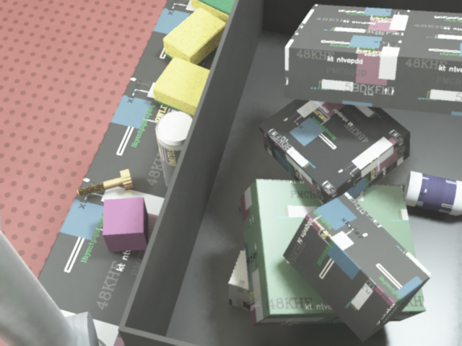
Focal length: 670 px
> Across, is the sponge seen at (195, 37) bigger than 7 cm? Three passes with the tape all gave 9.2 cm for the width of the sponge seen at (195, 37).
yes
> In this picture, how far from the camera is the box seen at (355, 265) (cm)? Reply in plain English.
The box seen at (355, 265) sits 65 cm from the camera.
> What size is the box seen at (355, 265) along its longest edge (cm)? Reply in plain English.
Along its longest axis, the box seen at (355, 265) measures 13.8 cm.
